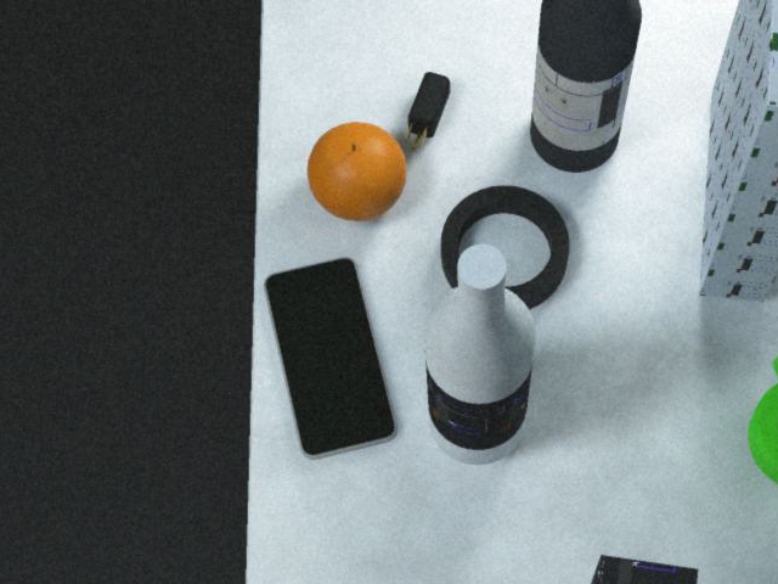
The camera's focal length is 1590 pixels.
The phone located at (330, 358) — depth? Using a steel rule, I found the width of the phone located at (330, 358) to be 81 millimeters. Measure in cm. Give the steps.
True span ≈ 8.1 cm (your figure)
Edges: (282, 369), (377, 346)
Span in pixels = √((377 − 282)² + (369 − 346)²) = 98 px
Depth = focal length × true span / span in pixels = 1590 × 8.1 / 98 = 131.4 cm
